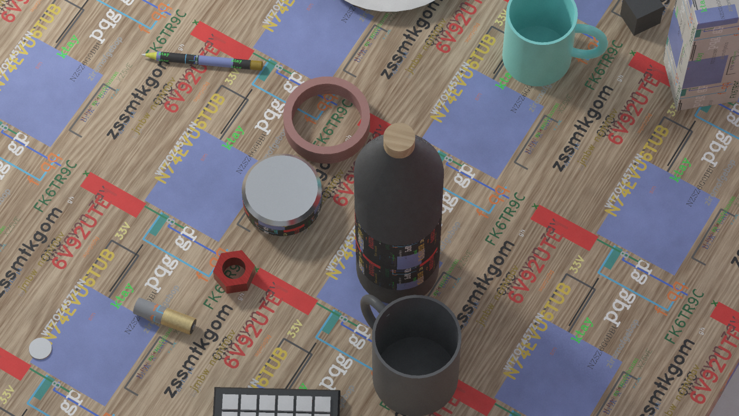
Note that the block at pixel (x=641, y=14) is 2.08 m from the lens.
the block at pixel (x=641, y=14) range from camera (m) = 2.08
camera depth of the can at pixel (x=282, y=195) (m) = 2.01
